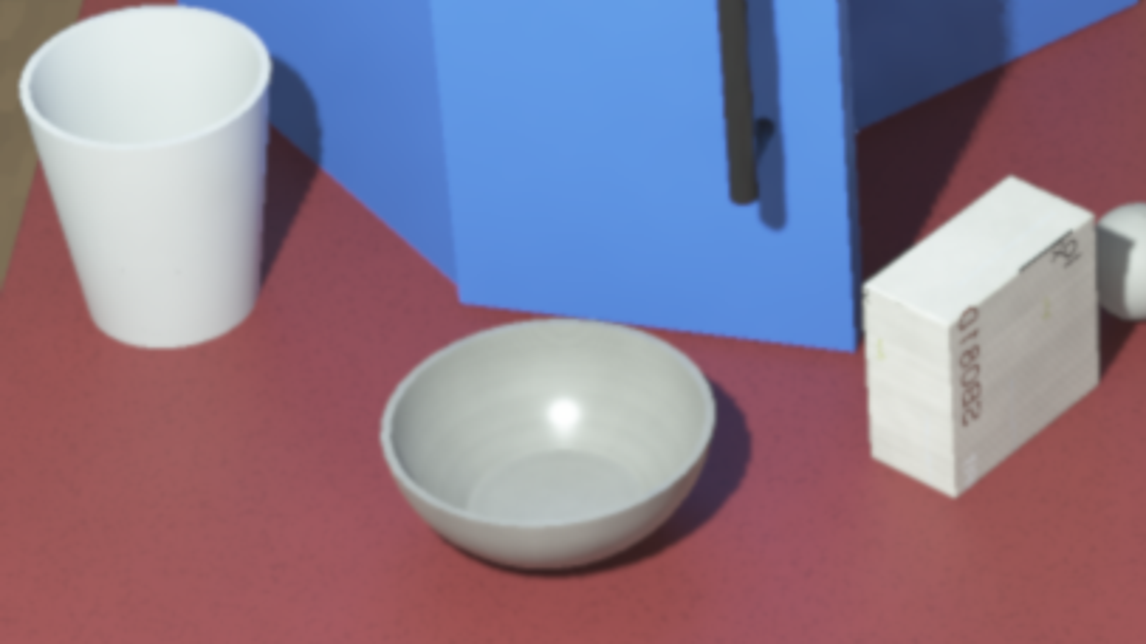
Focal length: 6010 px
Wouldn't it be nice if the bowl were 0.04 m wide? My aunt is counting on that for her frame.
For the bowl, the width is 0.11 m.
